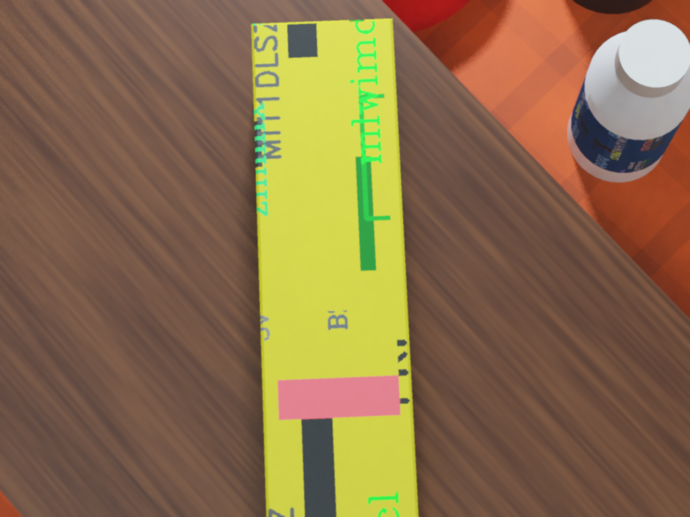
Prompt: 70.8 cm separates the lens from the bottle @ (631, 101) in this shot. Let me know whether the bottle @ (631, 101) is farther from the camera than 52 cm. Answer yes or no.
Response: Yes.

